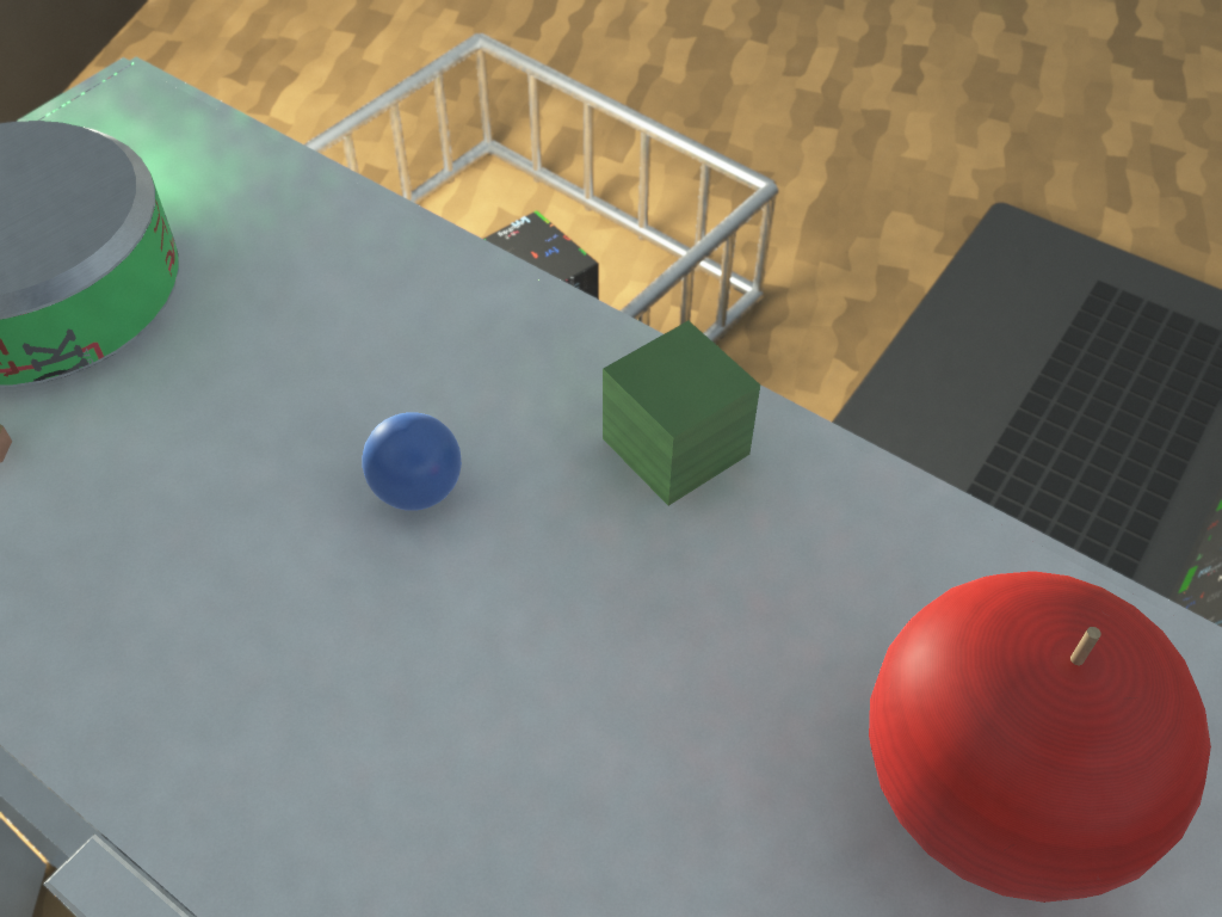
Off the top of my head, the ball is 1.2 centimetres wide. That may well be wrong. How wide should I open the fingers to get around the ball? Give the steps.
Depth ≈ 31.8 cm
Endpoints: (372, 431), (450, 490)
Apparent span = √((450 - 372)² + (490 - 431)²) = 98 px
Focal length ≈ 1240 px
True span = depth · apparent span / focal length = 31.8 · 98 / 1240 = 2.5 cm
